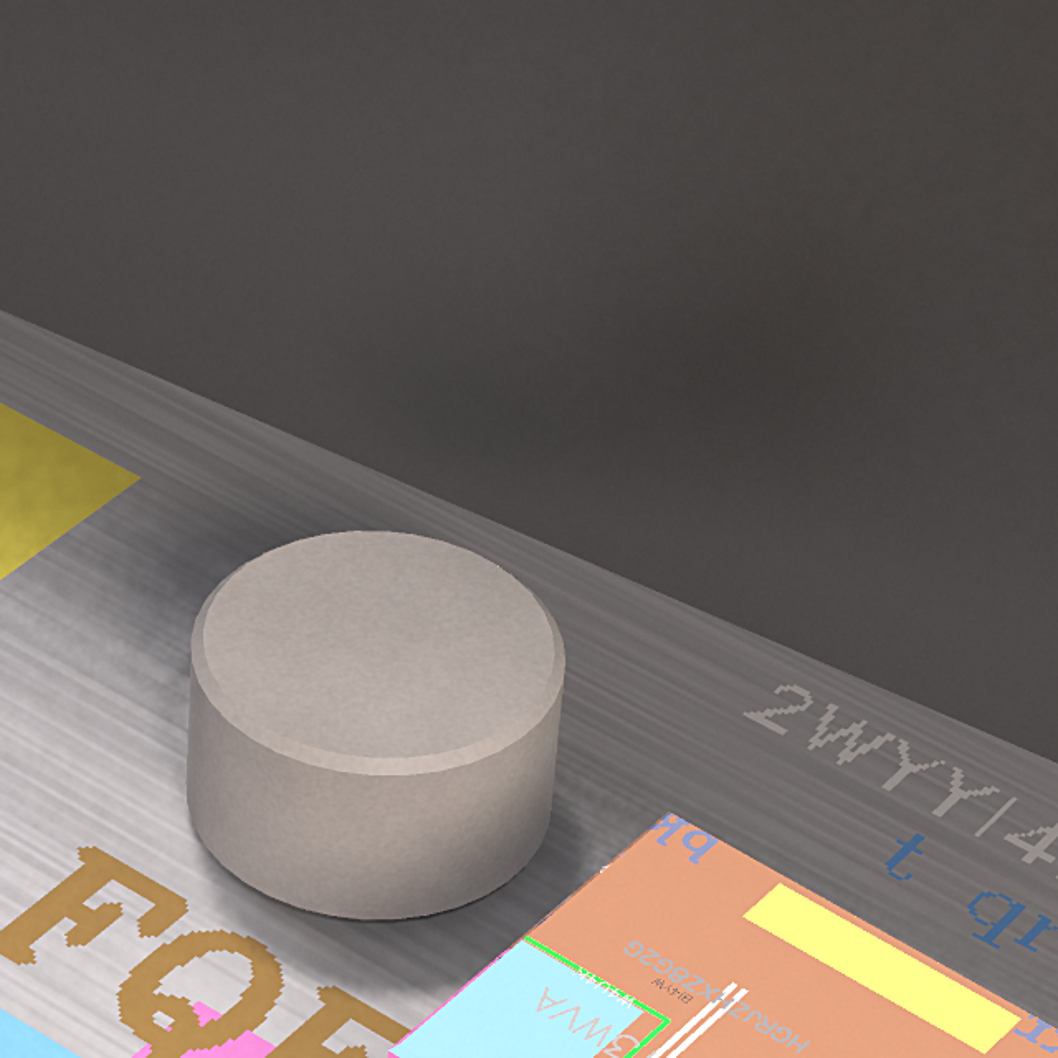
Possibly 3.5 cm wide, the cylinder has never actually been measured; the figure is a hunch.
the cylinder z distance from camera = 51.6 cm
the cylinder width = 4.1 cm
